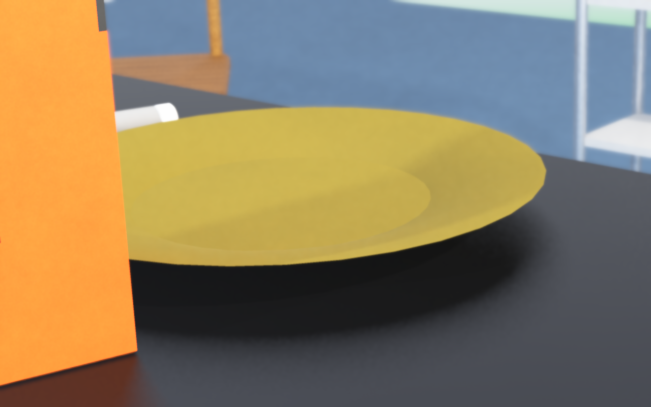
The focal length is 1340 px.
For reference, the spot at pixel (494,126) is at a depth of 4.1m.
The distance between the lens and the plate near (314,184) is 0.567m.
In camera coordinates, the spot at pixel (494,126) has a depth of 4.1m.
